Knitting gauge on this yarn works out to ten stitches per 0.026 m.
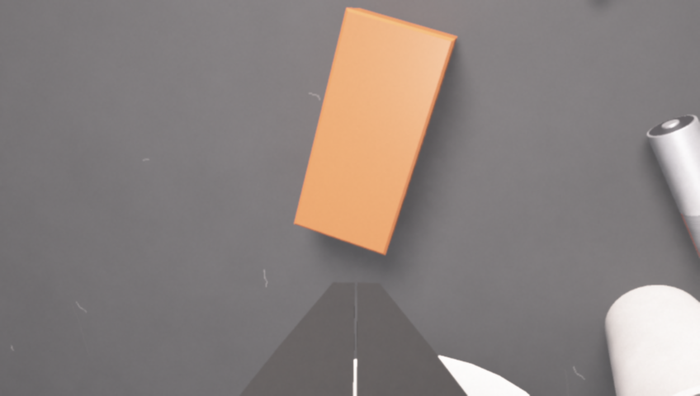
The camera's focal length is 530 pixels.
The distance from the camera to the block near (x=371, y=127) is 0.25 m.
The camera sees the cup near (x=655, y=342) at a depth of 0.23 m.
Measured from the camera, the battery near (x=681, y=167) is 0.24 m away.
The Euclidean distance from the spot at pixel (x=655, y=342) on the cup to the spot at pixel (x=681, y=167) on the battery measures 0.08 m.
